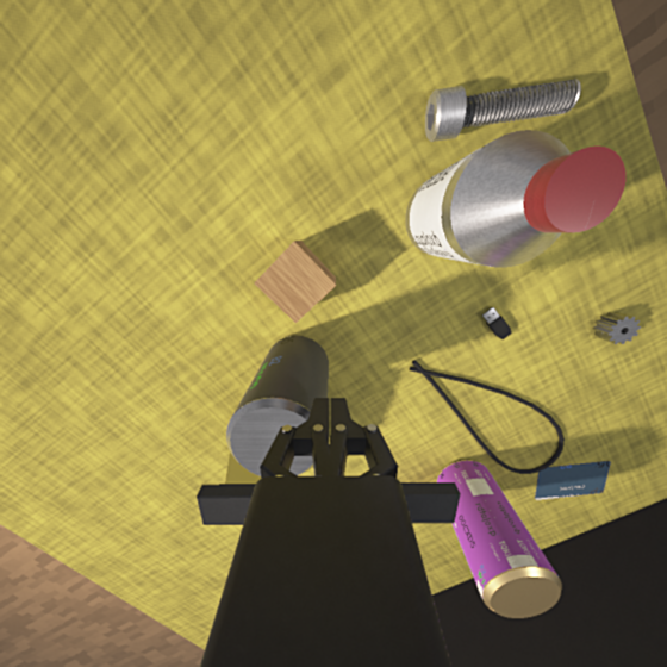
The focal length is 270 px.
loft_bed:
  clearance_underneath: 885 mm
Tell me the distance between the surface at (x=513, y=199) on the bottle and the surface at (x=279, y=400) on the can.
About 161 mm
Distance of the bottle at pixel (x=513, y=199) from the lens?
About 123 mm
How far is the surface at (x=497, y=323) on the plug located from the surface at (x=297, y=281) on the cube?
About 199 mm
